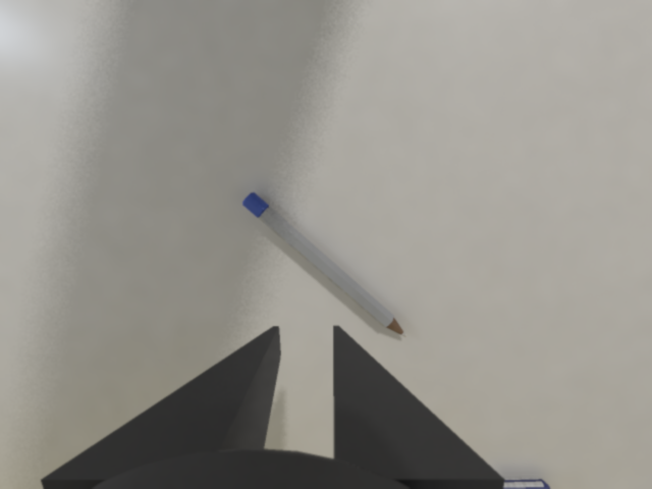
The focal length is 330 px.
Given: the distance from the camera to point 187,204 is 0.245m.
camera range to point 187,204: 0.245m
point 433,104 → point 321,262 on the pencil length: 0.131m
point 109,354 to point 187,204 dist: 0.154m
